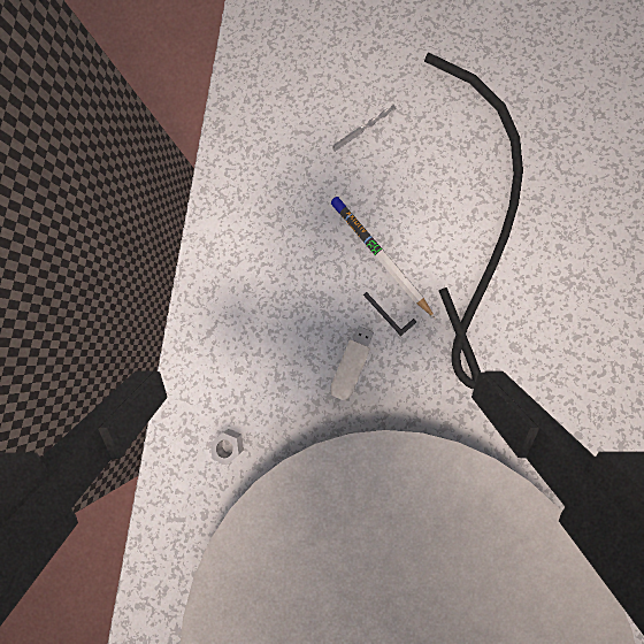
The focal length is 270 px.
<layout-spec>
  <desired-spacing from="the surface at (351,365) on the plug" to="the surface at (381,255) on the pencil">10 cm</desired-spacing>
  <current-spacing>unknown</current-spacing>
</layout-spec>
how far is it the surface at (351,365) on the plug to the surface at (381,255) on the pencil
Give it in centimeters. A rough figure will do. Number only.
8
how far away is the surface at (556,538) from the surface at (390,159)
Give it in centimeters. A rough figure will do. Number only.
28
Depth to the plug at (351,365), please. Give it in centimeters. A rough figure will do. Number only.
19
